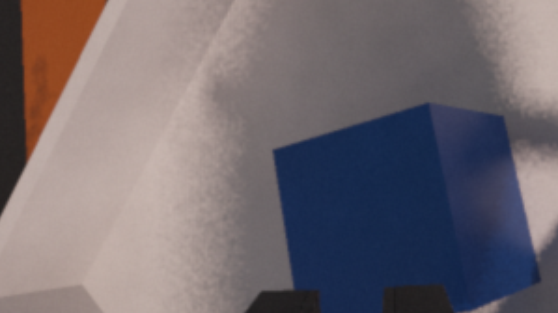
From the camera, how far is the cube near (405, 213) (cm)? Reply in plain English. Somewhere near 16 cm.
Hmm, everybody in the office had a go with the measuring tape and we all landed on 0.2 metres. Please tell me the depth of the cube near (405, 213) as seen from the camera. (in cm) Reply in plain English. I'll go with the given 20 cm.
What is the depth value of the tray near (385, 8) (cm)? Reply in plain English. 27.3 cm.
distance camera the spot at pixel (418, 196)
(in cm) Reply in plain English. 19.7 cm.
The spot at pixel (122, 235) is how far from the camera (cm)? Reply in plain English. 36.6 cm from the camera.
